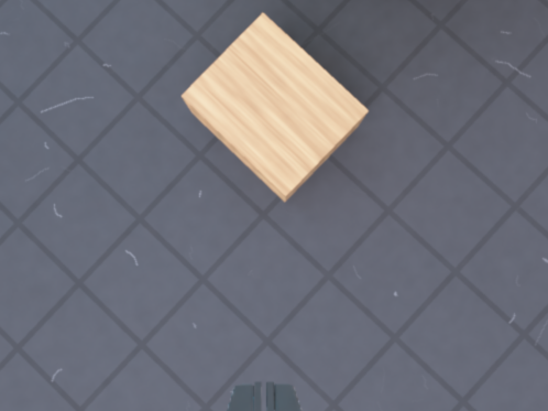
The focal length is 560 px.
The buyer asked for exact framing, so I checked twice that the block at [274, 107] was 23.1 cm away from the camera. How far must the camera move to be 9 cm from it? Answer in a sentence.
That comes to 14.1 cm.

